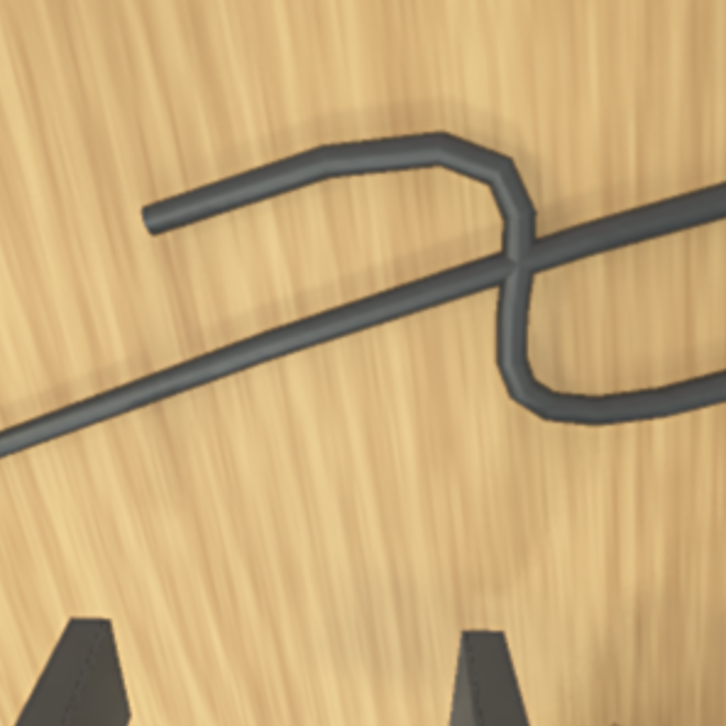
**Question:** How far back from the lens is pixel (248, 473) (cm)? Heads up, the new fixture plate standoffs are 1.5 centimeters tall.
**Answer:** Along the camera's viewing axis, pixel (248, 473) is 12.3 cm out.

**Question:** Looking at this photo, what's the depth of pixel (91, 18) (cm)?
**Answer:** In camera coordinates, pixel (91, 18) has a depth of 10.9 cm.

